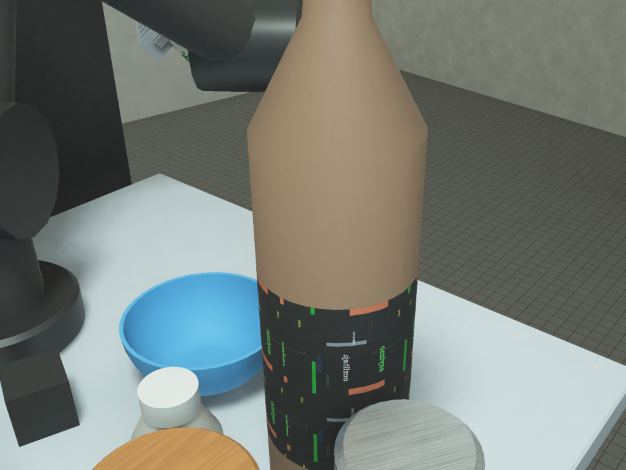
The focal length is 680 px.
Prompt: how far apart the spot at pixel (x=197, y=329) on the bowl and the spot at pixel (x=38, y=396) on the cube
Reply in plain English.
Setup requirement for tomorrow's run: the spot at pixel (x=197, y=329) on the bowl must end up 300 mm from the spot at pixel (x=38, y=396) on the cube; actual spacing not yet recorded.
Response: They're about 140 mm apart.

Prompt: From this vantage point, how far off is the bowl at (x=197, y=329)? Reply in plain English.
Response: Somewhere near 556 mm.

